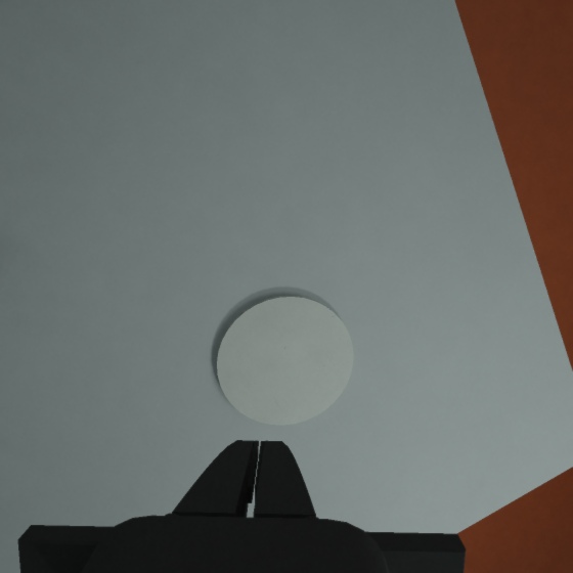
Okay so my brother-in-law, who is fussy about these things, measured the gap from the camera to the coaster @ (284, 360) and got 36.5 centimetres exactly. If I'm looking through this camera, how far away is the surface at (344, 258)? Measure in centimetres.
~35.7 centimetres
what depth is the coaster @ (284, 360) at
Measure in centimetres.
36.5 centimetres
